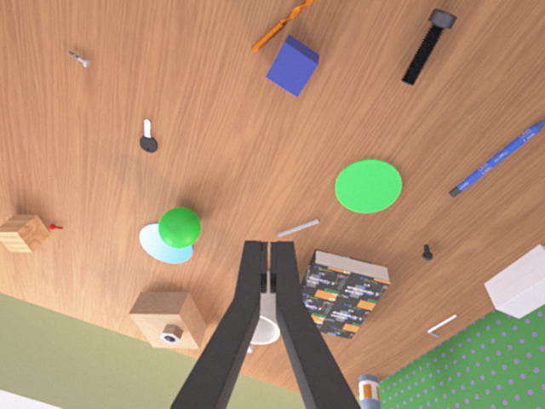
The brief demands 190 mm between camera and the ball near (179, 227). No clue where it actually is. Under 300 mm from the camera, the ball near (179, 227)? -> nope
